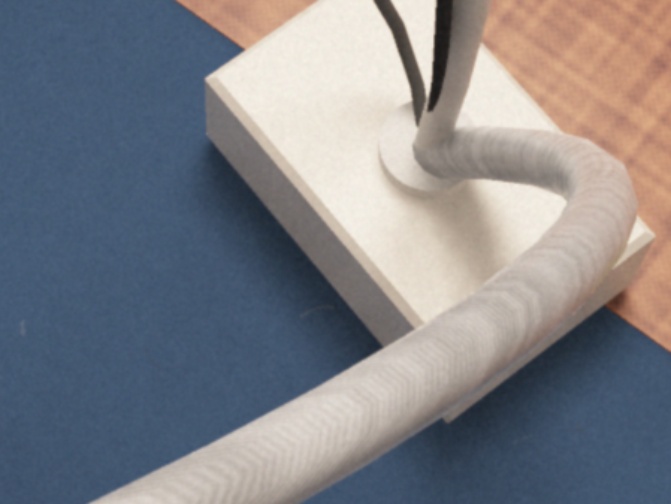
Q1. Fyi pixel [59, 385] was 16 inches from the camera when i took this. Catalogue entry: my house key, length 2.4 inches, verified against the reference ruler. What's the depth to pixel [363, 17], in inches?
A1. 16

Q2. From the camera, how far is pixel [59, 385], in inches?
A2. 16

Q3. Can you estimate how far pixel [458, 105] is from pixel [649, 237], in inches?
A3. 2

